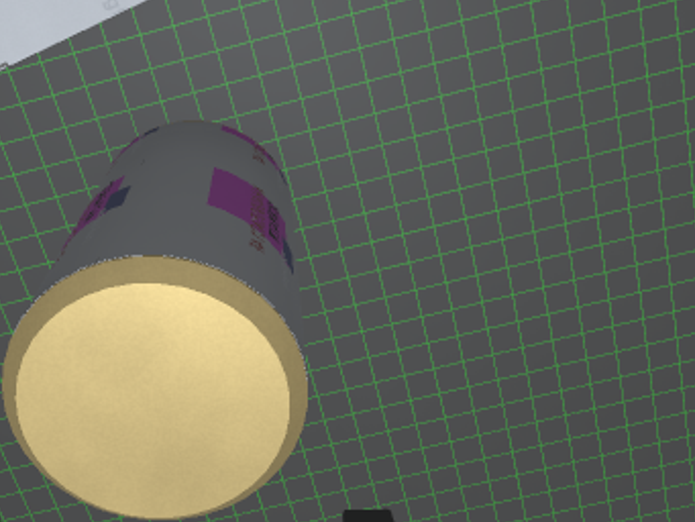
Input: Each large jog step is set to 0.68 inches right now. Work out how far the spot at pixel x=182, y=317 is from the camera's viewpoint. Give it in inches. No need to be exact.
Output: 7
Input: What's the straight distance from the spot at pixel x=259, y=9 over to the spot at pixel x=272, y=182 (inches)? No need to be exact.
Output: 2
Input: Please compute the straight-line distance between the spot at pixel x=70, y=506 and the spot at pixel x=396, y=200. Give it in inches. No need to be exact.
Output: 7
